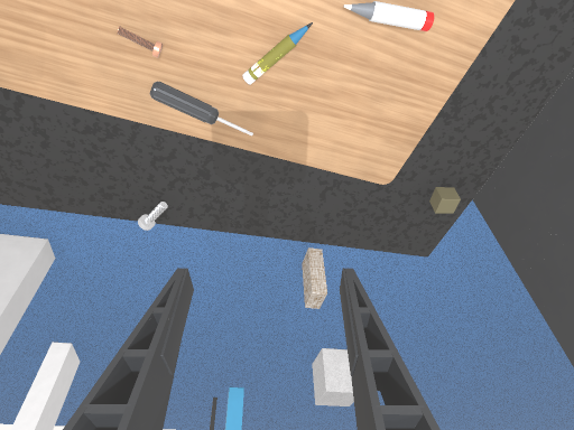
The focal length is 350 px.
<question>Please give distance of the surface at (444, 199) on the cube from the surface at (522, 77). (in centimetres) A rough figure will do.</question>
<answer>17 centimeters</answer>
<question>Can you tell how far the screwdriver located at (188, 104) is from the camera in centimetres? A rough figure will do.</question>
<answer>39 centimeters</answer>
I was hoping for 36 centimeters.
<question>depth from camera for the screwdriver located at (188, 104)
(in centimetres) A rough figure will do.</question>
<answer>39 centimeters</answer>
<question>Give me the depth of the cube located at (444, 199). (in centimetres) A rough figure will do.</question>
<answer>48 centimeters</answer>
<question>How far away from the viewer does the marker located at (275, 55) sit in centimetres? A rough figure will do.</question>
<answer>36 centimeters</answer>
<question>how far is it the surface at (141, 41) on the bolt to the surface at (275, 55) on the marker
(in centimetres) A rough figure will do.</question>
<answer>13 centimeters</answer>
